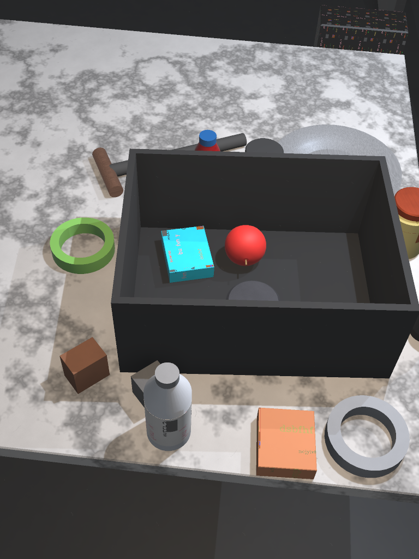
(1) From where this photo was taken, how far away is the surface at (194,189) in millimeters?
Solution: 1122
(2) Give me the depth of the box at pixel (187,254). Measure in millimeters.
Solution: 1123
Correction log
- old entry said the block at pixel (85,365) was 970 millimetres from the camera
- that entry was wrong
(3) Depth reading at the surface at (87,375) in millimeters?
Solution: 972
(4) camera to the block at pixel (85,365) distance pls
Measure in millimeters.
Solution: 957
